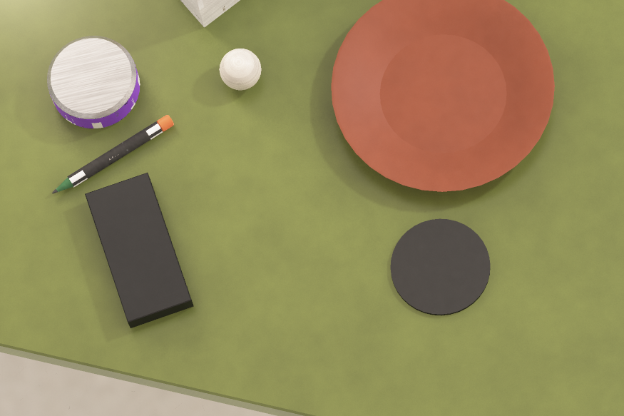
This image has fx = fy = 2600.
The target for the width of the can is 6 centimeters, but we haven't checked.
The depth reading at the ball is 247 centimeters.
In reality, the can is 8 centimeters wide.
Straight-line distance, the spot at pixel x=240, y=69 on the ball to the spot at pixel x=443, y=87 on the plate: 19 centimeters.
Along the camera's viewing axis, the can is 247 centimeters out.
